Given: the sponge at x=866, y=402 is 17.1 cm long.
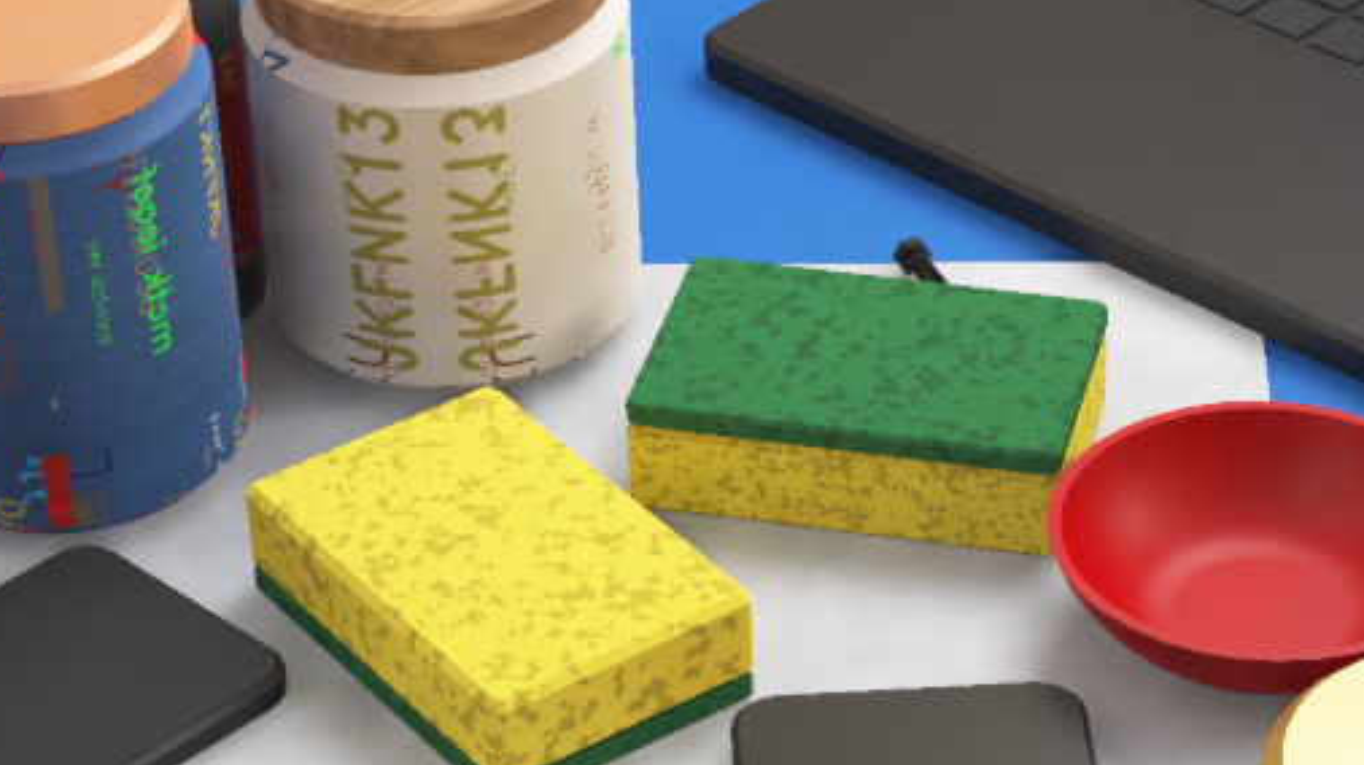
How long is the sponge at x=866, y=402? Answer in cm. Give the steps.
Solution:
Real size ~ 17.1 cm, as given
There's nothing to calculate: the length is 17.1 cm.
